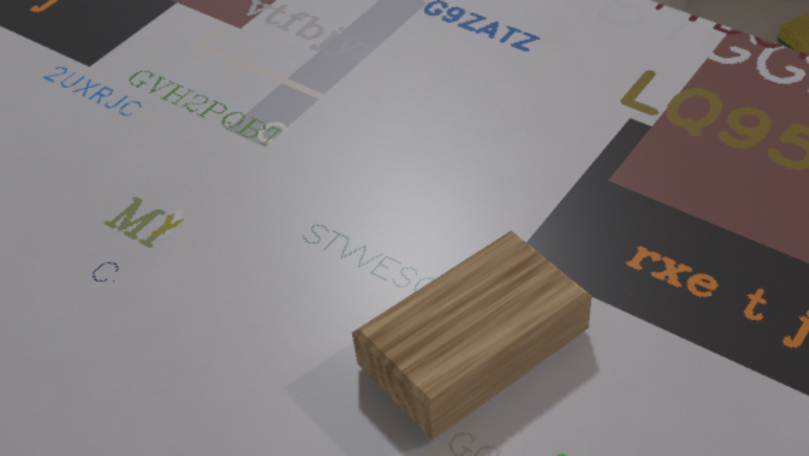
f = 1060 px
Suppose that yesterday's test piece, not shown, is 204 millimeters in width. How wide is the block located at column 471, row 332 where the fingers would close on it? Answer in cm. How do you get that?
Distance ~ 27.0 cm
Edges: (437, 278), (511, 382)
Size in pixels = sqrt((511 - 437)**2 + (382 - 278)**2) = 128 px
Real size = distance * size in pixels / focal length = 27.0 * 128 / 1060 = 3.3 cm
